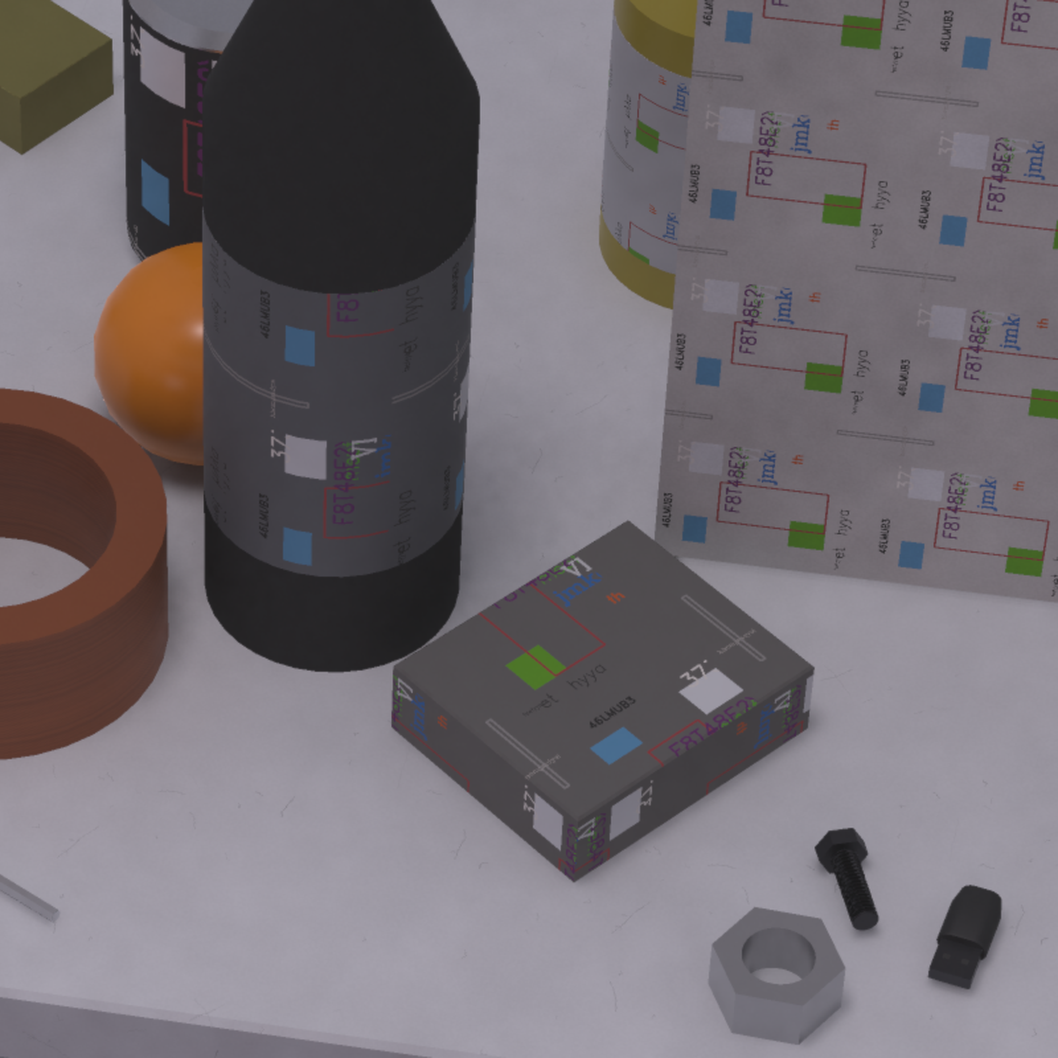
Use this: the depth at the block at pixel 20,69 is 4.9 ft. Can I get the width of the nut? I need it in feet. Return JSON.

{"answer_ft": 0.1}

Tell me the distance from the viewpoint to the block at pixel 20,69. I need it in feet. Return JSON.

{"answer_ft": 4.9}

